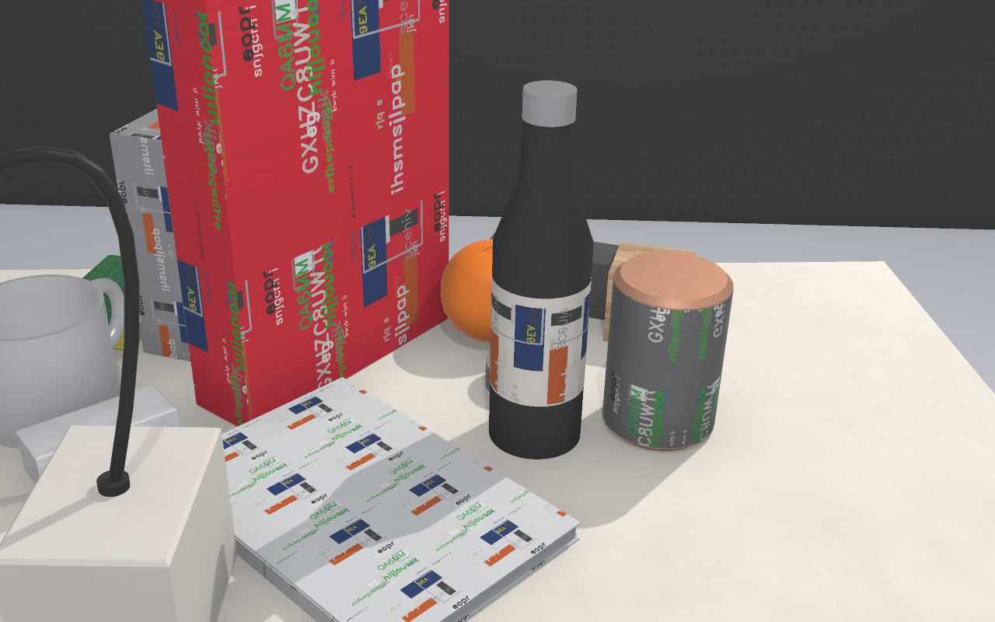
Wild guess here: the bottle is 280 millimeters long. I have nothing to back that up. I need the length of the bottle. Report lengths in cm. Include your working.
Depth ≈ 65.1 cm
Edges: (533, 459), (550, 80)
Size in the image = √((550 − 533)² + (459 − 80)²) = 379 px
Focal length ≈ 1100 px
Actual size = depth × size in the image ÷ focal length = 65.1 × 379 ÷ 1100 = 22.4 cm
